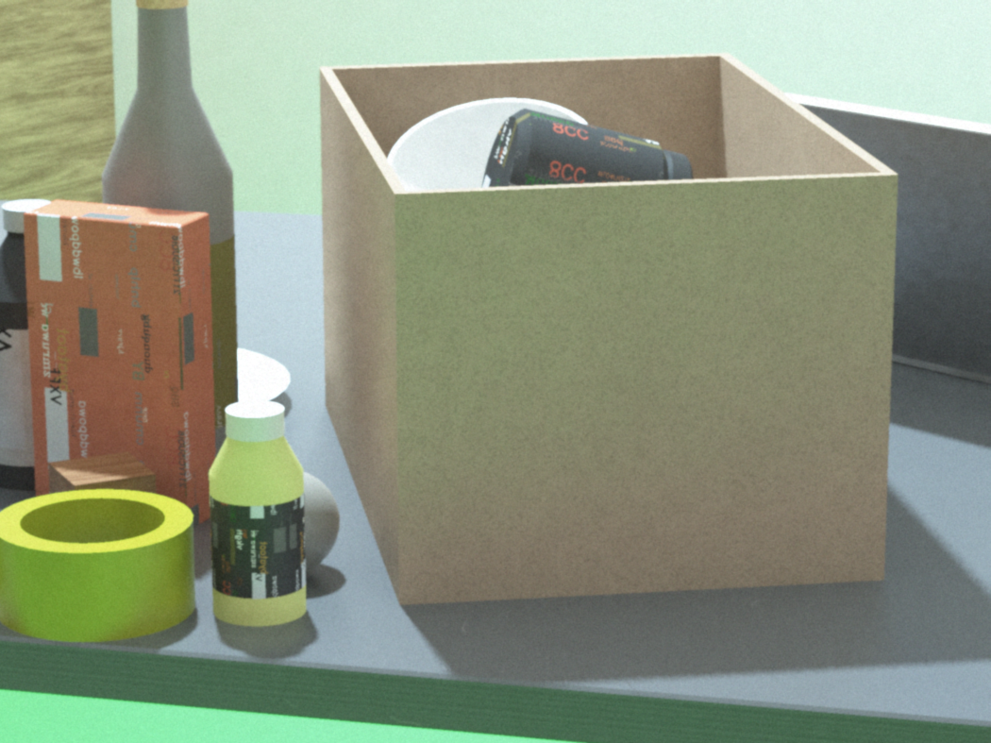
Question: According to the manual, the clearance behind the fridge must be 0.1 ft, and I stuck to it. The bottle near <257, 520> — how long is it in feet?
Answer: 0.4

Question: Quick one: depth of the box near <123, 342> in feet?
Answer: 5.6

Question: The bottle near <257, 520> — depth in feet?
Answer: 5.1

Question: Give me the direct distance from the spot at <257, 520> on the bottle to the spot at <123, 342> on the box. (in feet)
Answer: 0.6

